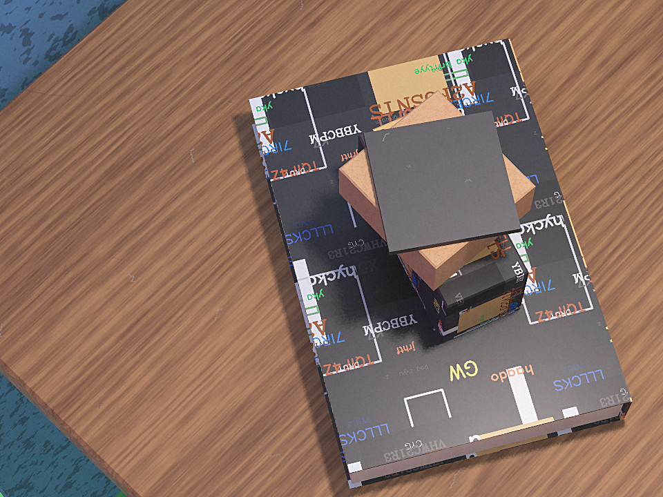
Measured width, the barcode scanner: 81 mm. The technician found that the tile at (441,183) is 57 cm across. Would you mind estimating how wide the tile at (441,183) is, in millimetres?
Roughly 57 mm. The 57 cm figure must have the wrong number or unit.
